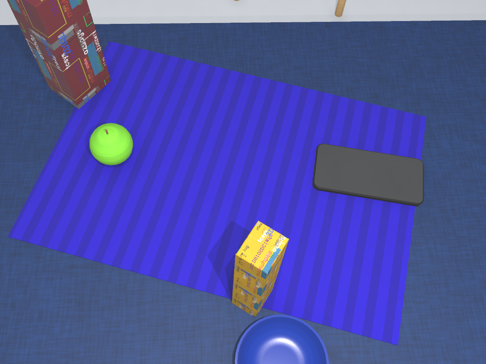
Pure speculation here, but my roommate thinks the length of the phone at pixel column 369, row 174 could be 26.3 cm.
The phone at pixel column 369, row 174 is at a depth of 74.5 cm.
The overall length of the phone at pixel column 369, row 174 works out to 16 cm.
